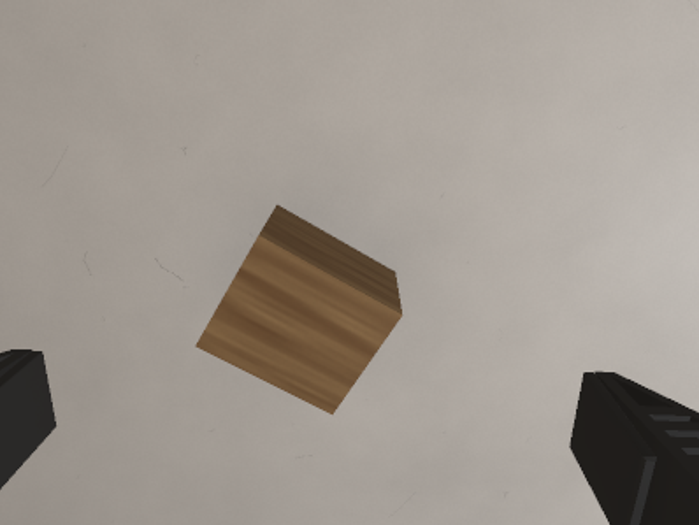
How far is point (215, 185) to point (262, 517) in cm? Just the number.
12
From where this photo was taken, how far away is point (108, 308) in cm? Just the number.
17
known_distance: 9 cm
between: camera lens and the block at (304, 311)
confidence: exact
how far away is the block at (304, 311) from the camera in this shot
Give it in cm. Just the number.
9
